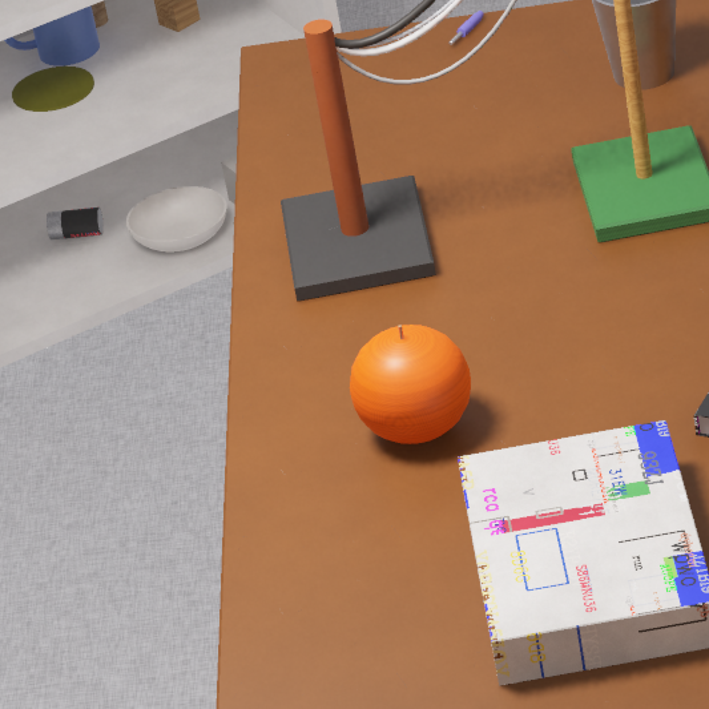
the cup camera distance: 8.6 feet
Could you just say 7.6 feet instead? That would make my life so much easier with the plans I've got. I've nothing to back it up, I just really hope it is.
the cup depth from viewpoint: 8.6 feet
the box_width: 0.5 feet
